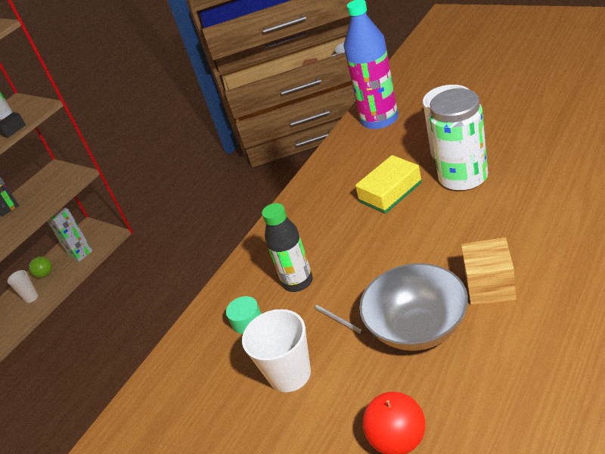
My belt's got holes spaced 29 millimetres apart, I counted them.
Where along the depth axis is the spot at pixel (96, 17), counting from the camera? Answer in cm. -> 436 centimetres or so.
